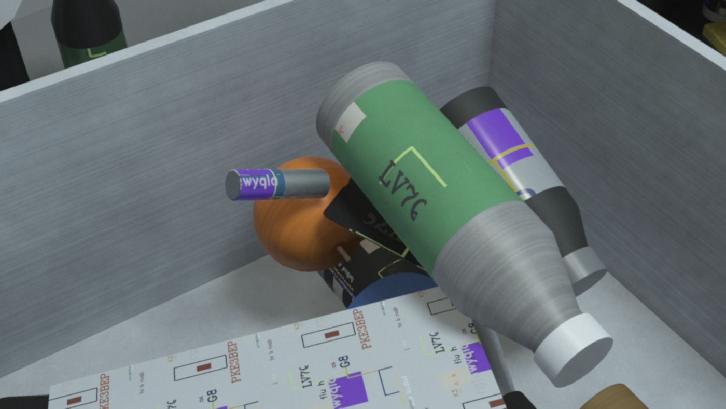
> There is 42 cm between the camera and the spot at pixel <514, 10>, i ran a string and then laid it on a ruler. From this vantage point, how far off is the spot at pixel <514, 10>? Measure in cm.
42
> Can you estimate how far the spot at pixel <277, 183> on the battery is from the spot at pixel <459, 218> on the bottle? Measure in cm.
7.1
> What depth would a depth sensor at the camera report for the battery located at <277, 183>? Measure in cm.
34
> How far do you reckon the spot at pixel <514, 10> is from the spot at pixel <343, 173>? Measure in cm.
11.5
